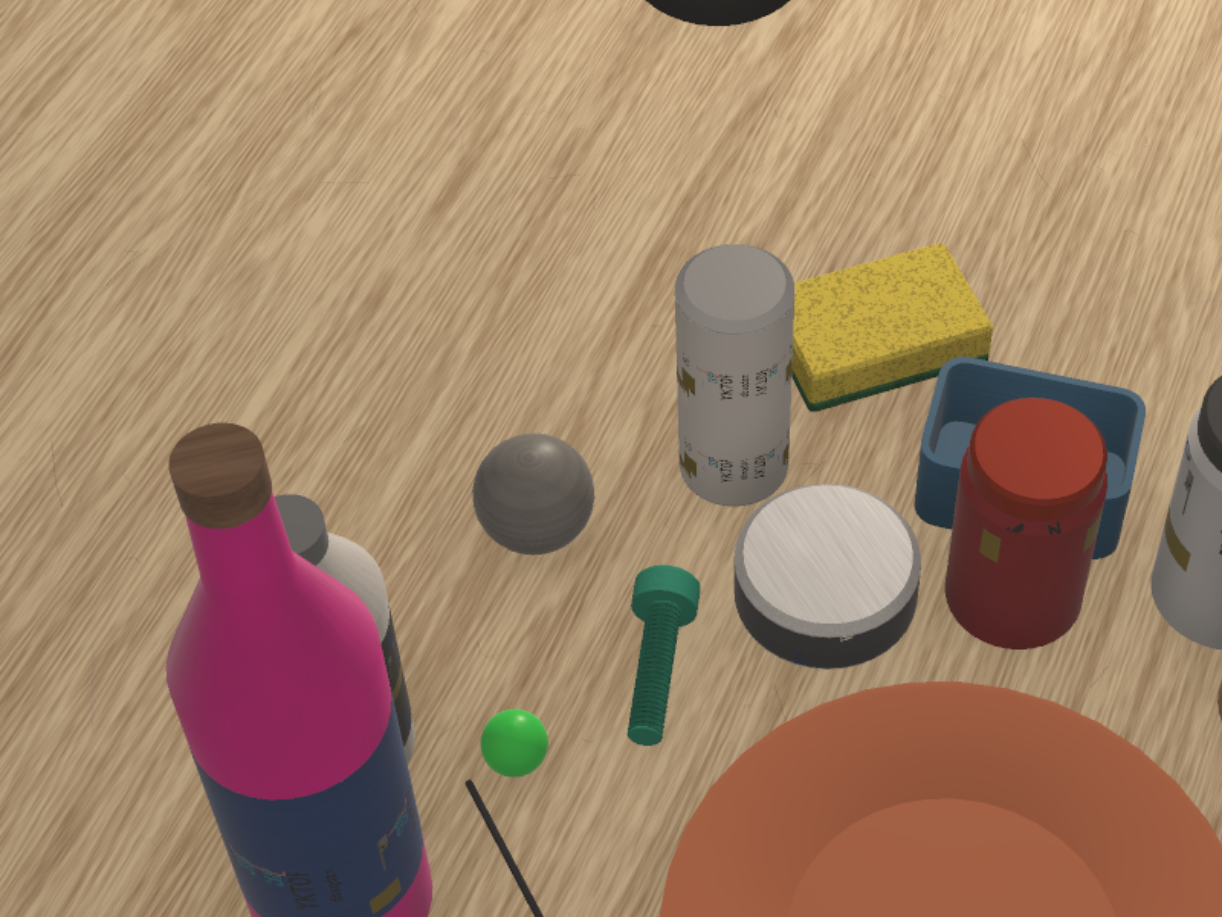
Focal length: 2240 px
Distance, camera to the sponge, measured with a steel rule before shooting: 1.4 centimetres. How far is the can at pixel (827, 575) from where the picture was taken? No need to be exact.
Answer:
101 centimetres
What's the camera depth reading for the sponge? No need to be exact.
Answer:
1.4 centimetres can't be right. It looks like about 111 centimetres.
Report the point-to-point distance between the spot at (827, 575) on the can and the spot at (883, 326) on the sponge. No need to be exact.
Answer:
16 centimetres
